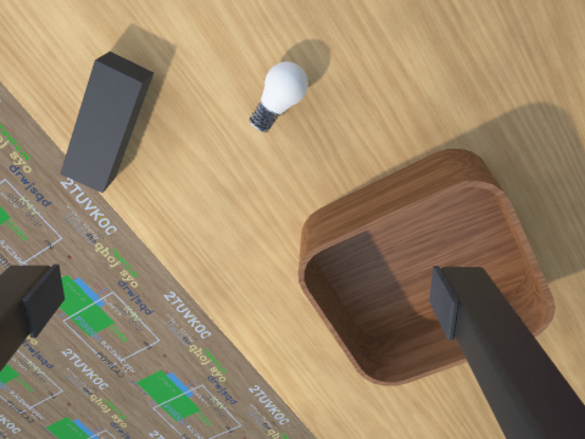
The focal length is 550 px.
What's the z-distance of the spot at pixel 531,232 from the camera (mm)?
299 mm.
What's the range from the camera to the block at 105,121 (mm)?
261 mm.
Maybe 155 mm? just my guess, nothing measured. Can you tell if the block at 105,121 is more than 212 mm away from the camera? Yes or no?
Yes.
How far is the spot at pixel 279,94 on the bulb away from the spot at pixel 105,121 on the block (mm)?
85 mm.
